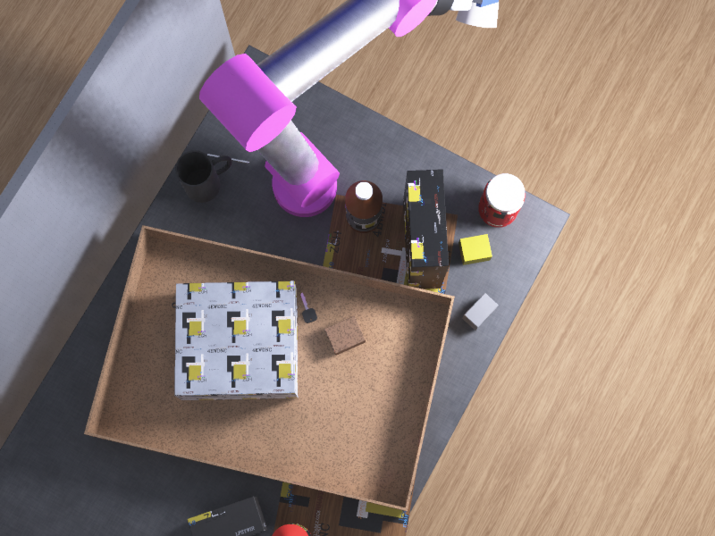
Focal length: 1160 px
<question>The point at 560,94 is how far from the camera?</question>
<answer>approx. 3.09 metres</answer>
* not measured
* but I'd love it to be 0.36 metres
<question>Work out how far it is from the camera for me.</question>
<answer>approx. 3.09 metres</answer>
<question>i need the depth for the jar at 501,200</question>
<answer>approx. 2.14 metres</answer>
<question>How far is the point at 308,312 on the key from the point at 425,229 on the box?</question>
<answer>approx. 0.32 metres</answer>
